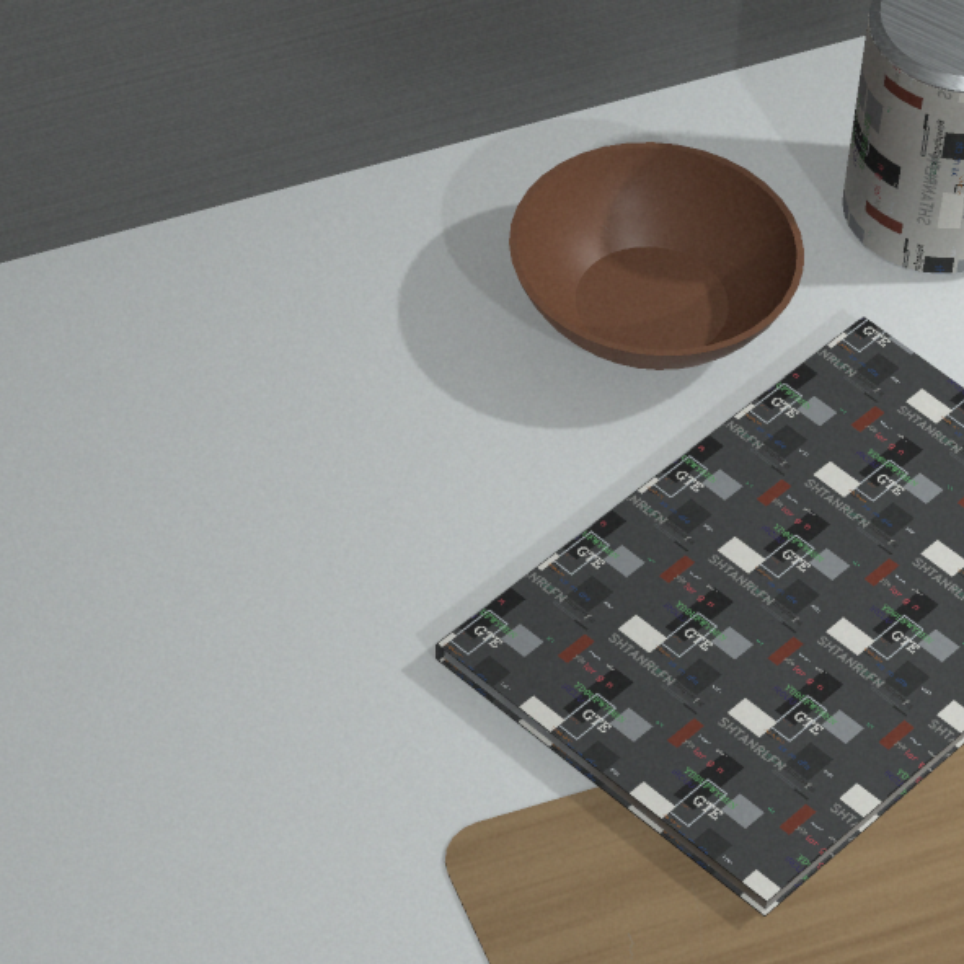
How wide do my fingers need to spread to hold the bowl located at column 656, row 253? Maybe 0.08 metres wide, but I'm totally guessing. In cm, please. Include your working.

Depth: about 167.3 cm
Opposite edges: (511, 256), (803, 256)
Apparent span = 803 - 511 = 292 px
Focal length: about 4270 px
Actual span = depth * apparent span / focal length = 167.3 * 292 / 4270 = 11.4 cm
